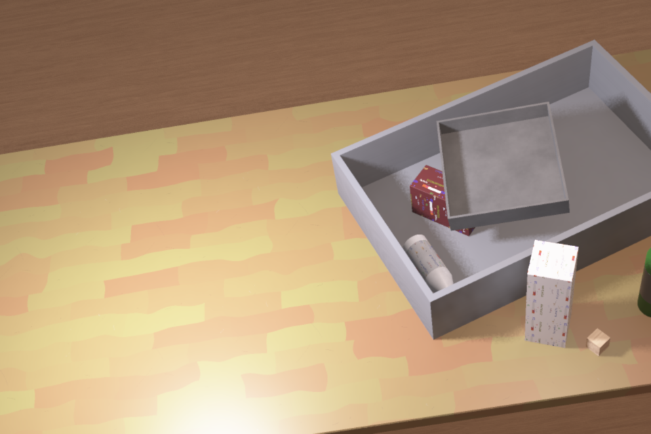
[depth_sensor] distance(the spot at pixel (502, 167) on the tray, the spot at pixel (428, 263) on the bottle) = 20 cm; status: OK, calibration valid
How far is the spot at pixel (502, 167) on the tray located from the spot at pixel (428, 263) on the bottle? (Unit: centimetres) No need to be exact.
20 cm.
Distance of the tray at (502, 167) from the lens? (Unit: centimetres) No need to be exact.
Approximately 160 cm.
